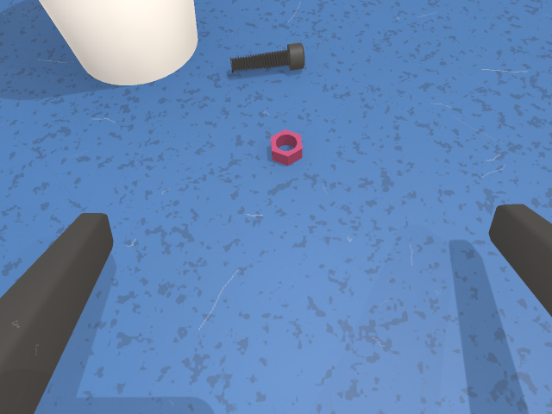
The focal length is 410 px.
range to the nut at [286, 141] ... 134 mm.
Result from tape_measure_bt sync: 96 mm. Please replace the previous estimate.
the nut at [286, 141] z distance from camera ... 96 mm.
